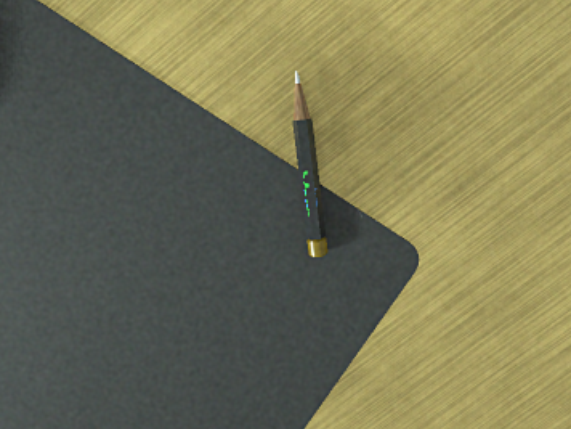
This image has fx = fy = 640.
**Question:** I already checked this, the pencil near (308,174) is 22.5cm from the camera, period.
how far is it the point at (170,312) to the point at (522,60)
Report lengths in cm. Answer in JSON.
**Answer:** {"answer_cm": 15.8}

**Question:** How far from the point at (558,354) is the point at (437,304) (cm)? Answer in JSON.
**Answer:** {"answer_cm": 5}

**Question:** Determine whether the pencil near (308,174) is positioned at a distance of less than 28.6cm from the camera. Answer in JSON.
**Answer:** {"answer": true}

